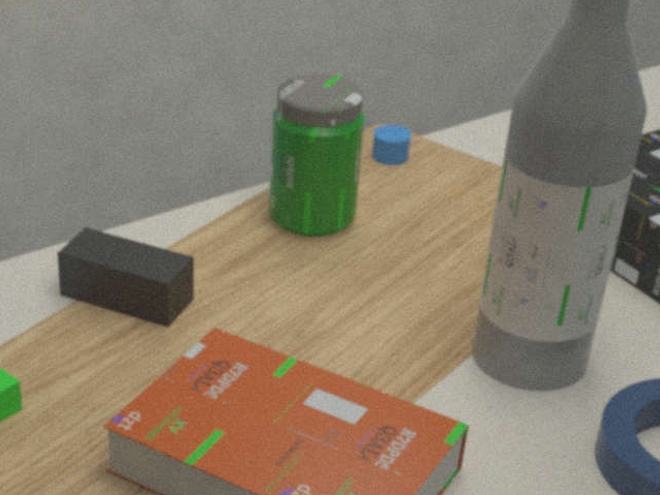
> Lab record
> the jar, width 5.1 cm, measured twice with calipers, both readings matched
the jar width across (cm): 5.1
